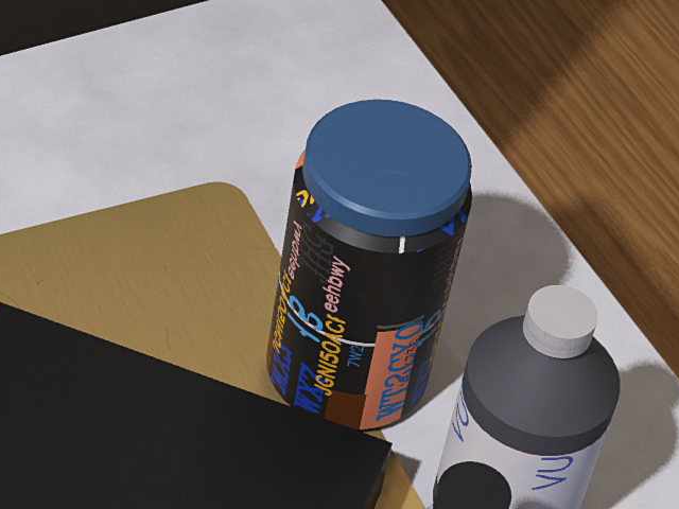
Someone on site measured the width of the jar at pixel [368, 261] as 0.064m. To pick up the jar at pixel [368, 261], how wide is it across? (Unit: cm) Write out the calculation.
Physical span = 6.4 cm (given)
No estimate is needed, so the answer is 6.4 cm.
